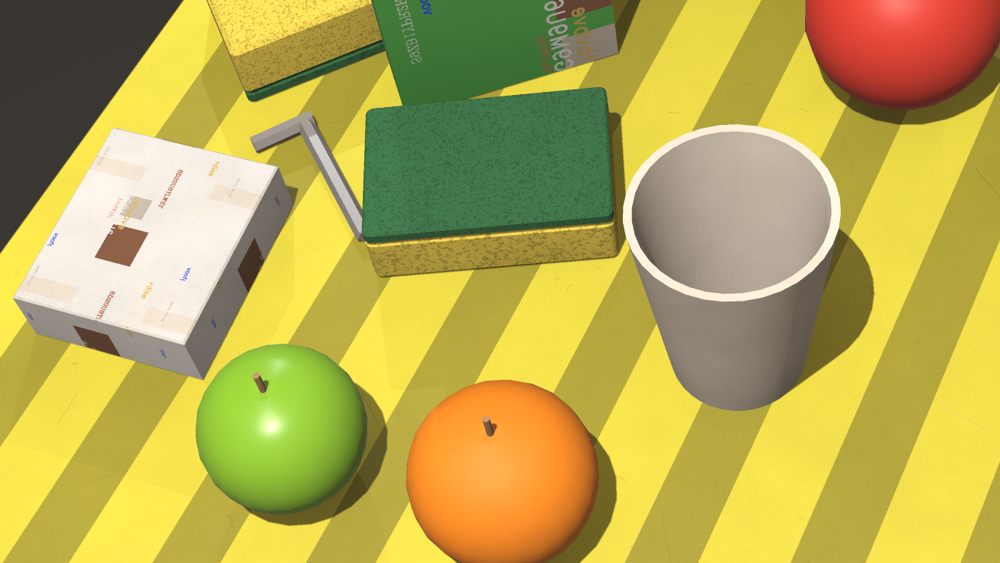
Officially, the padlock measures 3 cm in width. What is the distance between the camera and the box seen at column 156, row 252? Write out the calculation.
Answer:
True span: about 8.1 cm
Opposite edges: (68, 203), (246, 295)
Span in the image = sqrt((246 - 68)^2 + (295 - 203)^2) = 200 px
Focal length: about 1840 px
Distance = focal length * true span / span in the image = 1840 * 8.1 / 200 = 74.5 cm
